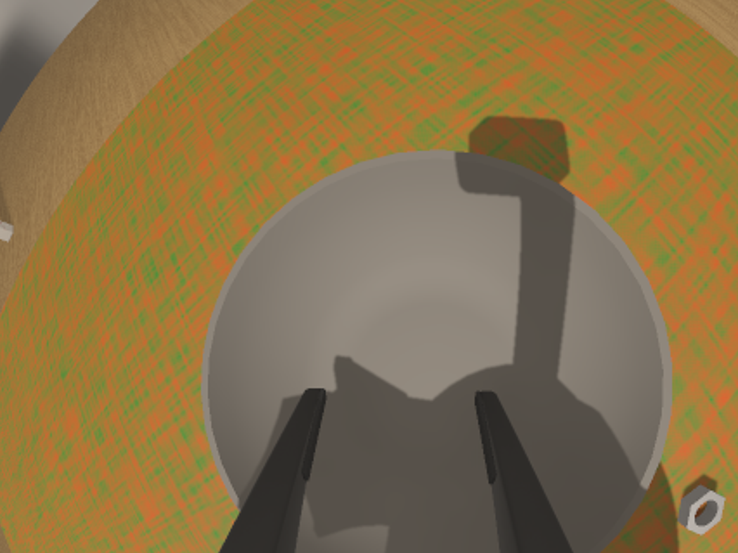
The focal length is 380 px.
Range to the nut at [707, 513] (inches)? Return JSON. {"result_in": 3}
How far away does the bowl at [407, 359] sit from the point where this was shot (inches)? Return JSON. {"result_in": 4.9}
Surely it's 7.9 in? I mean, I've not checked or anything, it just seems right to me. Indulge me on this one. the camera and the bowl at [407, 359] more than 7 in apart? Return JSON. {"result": false}
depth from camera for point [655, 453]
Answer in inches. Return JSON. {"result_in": 2.7}
